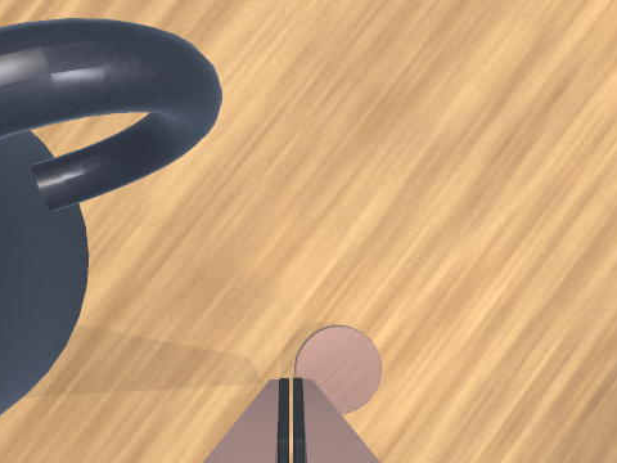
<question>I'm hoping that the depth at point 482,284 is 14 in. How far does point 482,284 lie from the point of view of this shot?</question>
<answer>Around 6 in.</answer>
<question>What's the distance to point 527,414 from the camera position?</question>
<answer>Around 6 in.</answer>
